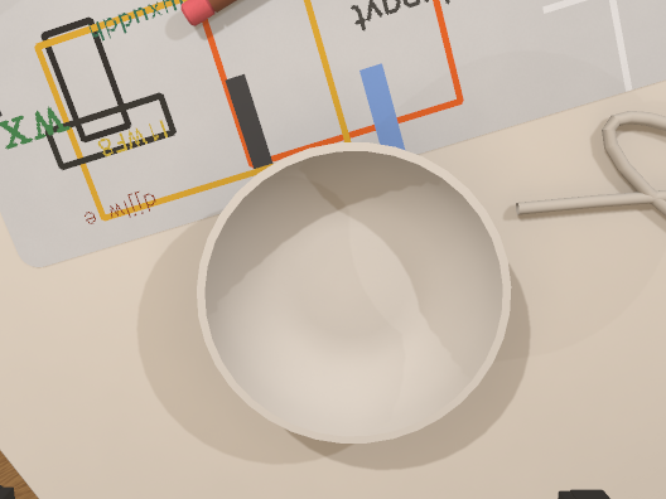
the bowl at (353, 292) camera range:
10 inches.
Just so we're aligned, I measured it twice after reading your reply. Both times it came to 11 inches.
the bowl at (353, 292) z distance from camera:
11 inches.
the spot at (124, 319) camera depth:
11 inches.
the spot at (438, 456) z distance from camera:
12 inches.
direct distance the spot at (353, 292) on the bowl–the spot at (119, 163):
5 inches.
